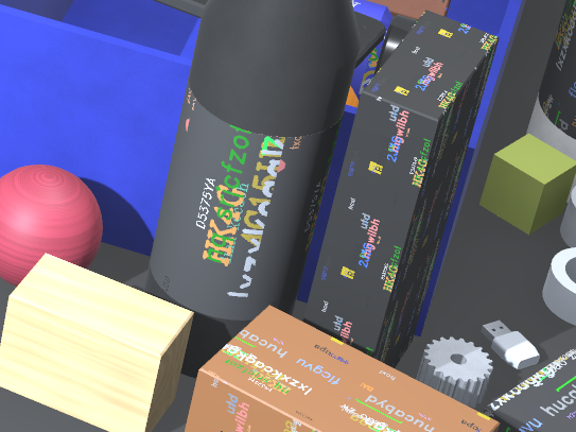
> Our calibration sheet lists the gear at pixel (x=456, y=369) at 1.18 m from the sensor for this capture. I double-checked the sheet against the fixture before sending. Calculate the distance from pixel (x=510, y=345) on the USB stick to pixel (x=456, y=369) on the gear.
about 0.05 m
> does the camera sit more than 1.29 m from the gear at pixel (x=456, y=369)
no
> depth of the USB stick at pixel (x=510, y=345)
about 1.22 m
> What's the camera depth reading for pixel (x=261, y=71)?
about 1.08 m
